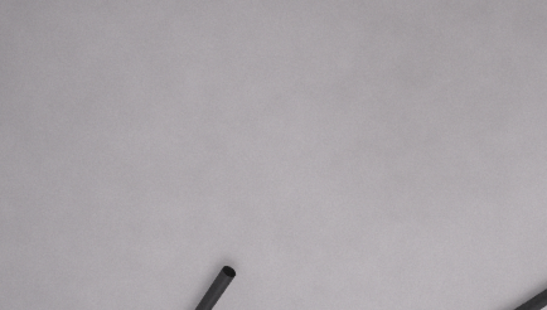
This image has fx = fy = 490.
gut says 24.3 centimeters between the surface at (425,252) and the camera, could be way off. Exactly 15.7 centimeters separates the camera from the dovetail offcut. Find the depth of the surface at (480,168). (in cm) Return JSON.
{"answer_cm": 15.4}
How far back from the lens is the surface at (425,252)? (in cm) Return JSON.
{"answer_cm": 16.9}
